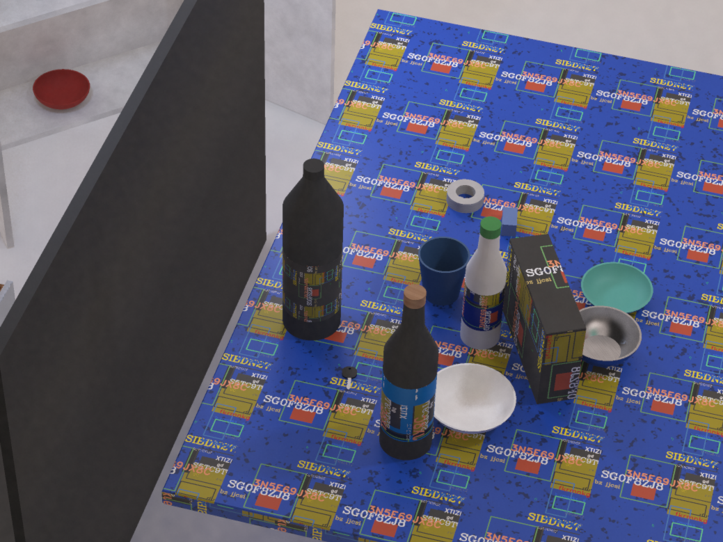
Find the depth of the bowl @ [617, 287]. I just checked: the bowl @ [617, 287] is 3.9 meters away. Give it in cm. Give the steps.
Depth ≈ 390.0 cm (from the question)
So the depth is 390.0 cm.
